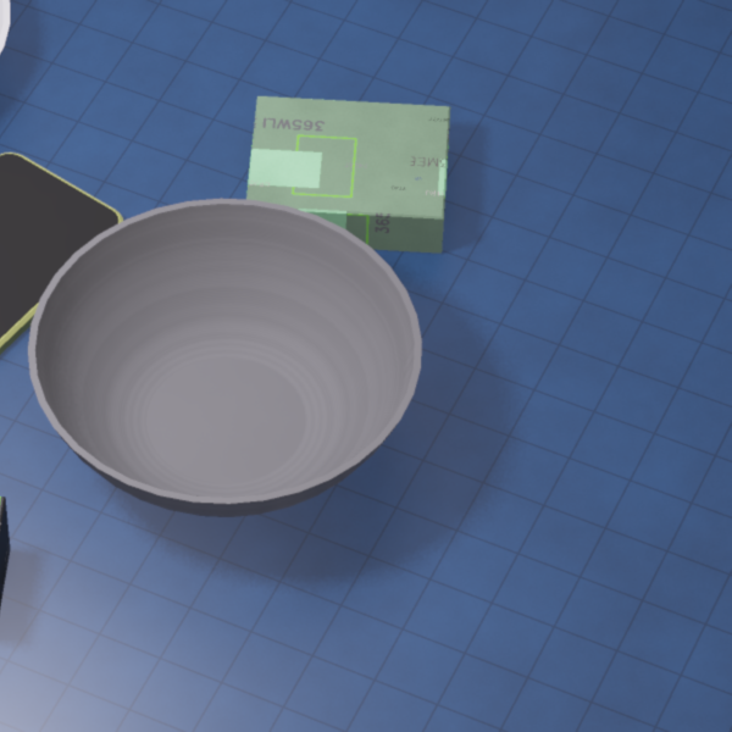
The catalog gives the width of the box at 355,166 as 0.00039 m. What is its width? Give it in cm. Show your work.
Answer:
0.00039 m can't be right, so I'll go by the picture.
Distance from the camera ≈ 164.6 cm
Edge pixels: (251, 168), (445, 180)
Apparent size = √((445 - 251)² + (180 - 168)²) = 194 px
Focal length ≈ 3680 px
Physical size = distance from the camera · apparent size / focal length = 164.6 · 194 / 3680 = 8.7 cm
